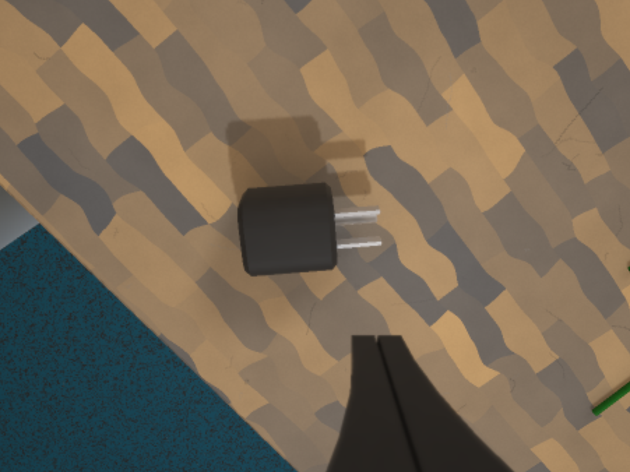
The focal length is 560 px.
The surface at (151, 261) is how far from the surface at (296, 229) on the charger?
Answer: About 76 mm.
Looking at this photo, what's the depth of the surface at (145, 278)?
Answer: About 246 mm.
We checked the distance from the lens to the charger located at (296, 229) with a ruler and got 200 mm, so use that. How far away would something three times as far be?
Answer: 600 mm.
